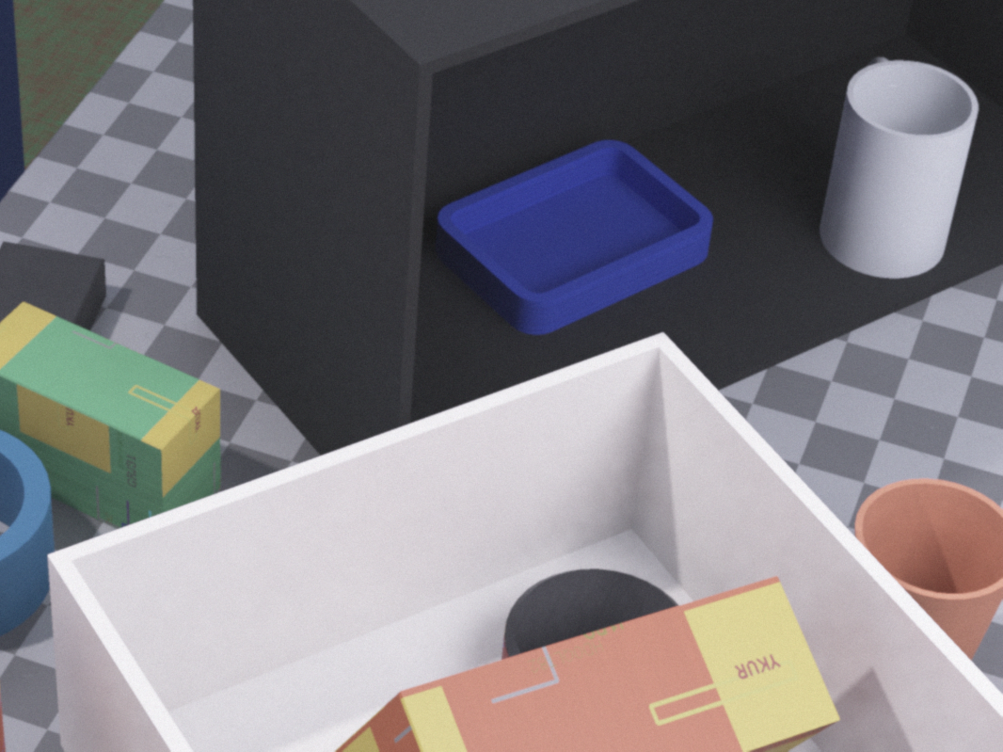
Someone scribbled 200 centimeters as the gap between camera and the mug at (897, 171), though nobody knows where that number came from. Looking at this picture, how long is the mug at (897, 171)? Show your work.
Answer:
Distance ≈ 137.0 cm
Endpoints: (873, 274), (920, 63)
Size in pixels = √((920 − 873)² + (274 − 63)²) = 216 px
Focal length ≈ 2600 px
Physical size = distance × size in pixels ÷ focal length = 137.0 × 216 ÷ 2600 = 11.4 cm
